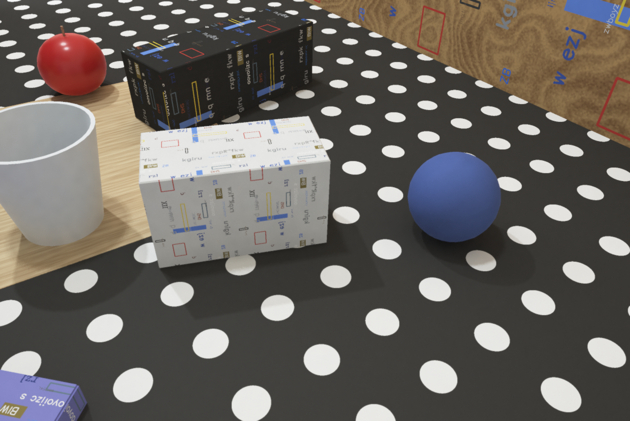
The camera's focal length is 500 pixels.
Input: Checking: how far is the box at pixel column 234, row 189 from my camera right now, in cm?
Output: Approx. 33.1 cm
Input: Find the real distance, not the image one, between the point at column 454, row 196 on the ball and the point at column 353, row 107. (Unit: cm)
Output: Approx. 24 cm
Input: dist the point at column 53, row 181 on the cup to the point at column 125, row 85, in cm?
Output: Approx. 28.4 cm
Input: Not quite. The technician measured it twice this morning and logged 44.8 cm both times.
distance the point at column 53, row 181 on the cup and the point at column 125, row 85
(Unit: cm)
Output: 44.8 cm
